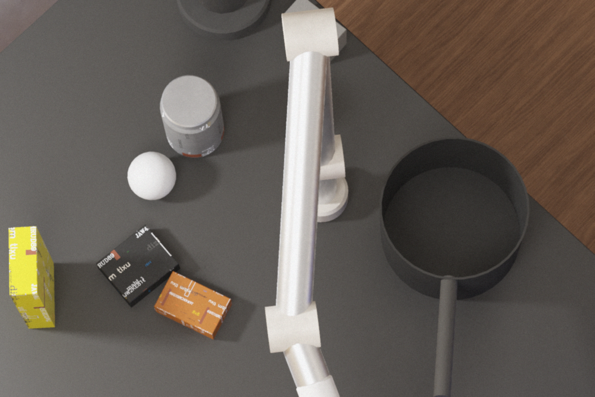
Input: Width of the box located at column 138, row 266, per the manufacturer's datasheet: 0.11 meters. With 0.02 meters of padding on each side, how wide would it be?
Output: 0.15 meters.
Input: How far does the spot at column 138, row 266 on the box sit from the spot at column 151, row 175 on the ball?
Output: 0.16 meters.
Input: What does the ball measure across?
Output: 0.08 meters.
